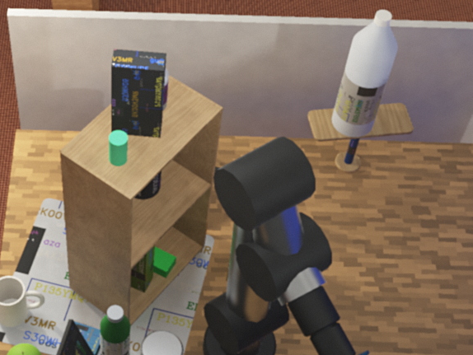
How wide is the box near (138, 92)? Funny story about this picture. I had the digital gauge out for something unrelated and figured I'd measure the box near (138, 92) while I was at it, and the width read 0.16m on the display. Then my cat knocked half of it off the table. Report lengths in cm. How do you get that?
Real span ≈ 16.0 cm, as given
There's nothing to calculate: the width is 16.0 cm.
